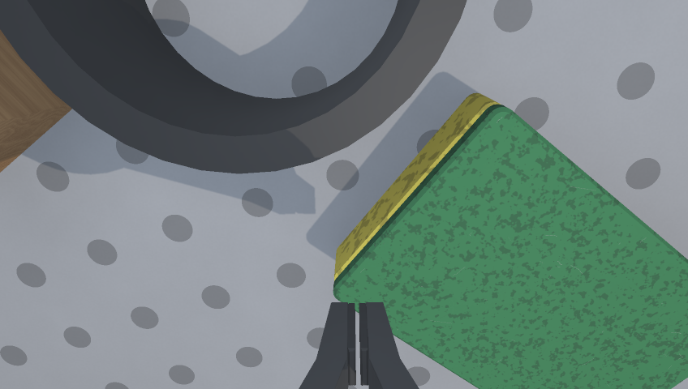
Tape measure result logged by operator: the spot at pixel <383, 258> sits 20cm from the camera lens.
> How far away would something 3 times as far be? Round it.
60cm
